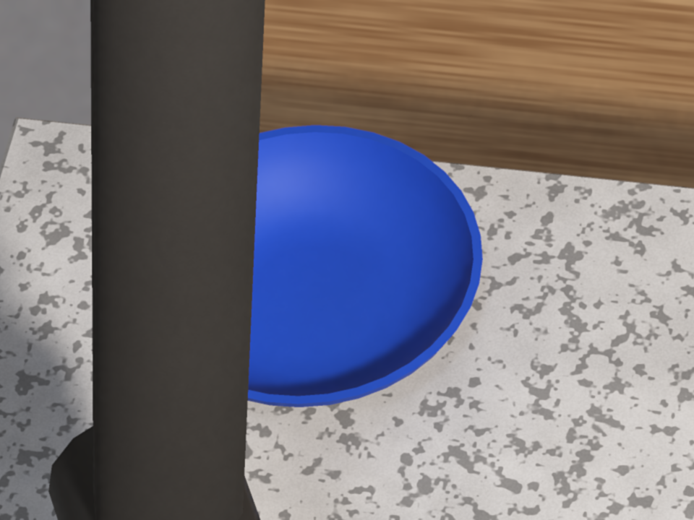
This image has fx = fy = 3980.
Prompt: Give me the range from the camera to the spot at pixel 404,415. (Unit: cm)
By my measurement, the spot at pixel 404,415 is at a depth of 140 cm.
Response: 140 centimetres.

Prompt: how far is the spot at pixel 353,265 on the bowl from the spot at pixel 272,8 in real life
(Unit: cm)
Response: 41.4 centimetres.

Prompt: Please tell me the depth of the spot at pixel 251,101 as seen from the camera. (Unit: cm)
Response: 102.2 centimetres.

